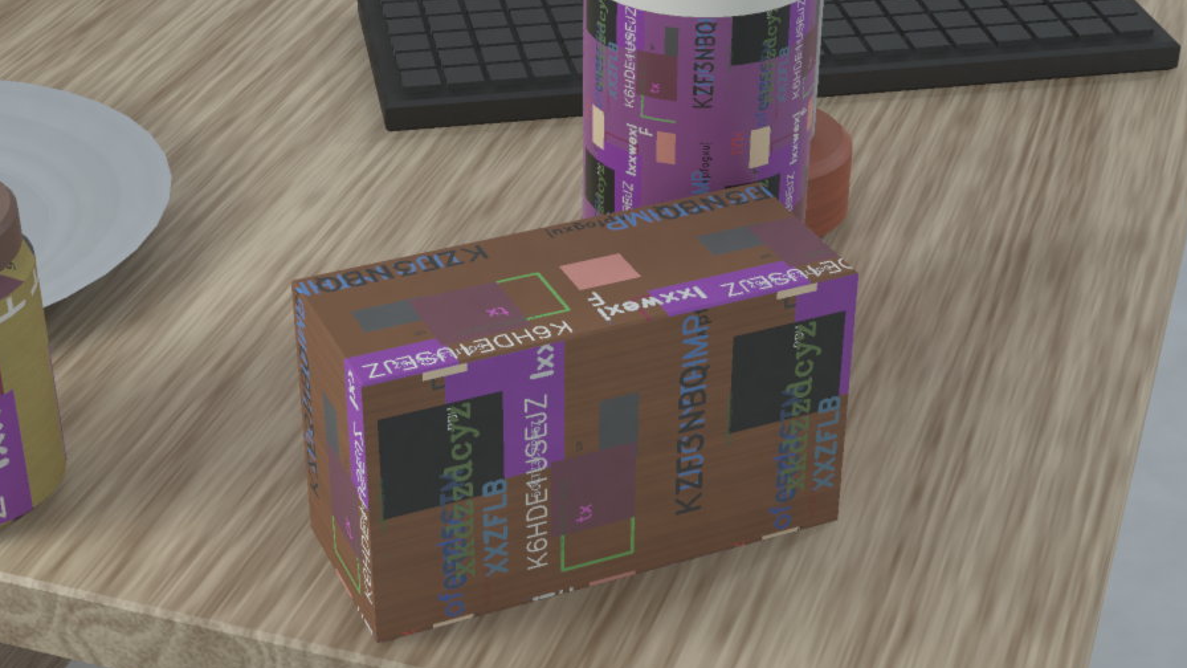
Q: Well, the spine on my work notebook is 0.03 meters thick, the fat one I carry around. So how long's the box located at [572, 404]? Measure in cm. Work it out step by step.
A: Depth ≈ 67.6 cm
Endpoints: (307, 467), (851, 352)
Size in pixels = √((851 − 307)² + (467 − 352)²) = 556 px
Focal length ≈ 2190 px
Physical size = depth × size in pixels ÷ focal length = 67.6 × 556 ÷ 2190 = 17.2 cm
